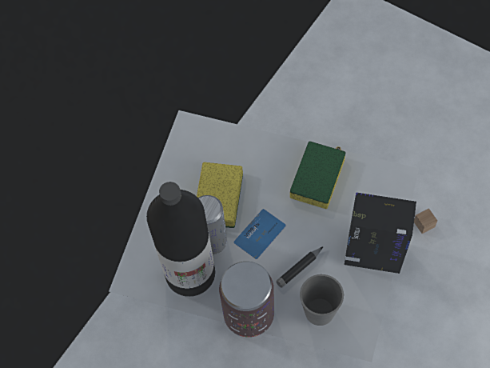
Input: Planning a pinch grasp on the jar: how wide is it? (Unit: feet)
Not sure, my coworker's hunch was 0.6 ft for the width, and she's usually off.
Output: Probably around 0.3 ft.
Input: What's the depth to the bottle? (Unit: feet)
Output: Roughly 4.2 ft.
